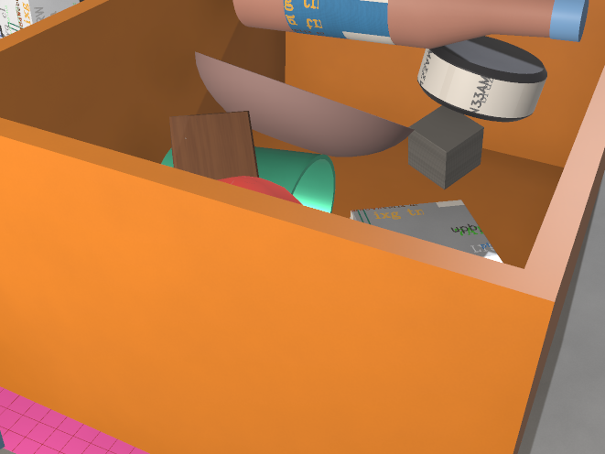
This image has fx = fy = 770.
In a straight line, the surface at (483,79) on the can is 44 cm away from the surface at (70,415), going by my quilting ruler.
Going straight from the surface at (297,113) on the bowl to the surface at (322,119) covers 2 cm.
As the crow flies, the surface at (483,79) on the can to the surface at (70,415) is 44 cm.
